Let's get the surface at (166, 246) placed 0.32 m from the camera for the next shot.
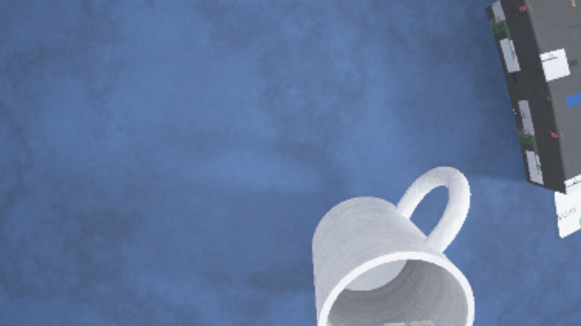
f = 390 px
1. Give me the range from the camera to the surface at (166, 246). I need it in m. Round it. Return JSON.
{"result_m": 0.26}
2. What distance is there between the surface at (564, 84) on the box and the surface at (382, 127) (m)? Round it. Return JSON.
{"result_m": 0.12}
